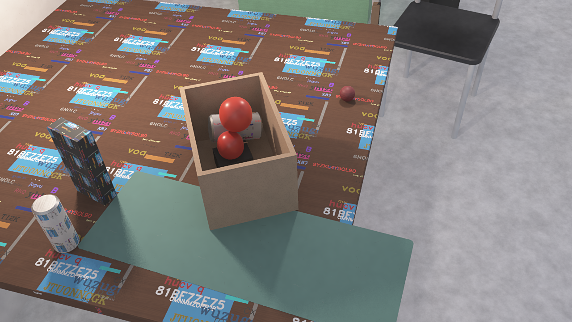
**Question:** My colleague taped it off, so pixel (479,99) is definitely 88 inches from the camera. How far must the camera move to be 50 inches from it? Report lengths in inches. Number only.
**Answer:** 38

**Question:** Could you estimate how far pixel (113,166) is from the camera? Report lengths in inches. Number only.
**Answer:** 40.6

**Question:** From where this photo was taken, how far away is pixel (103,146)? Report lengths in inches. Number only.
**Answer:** 42.3

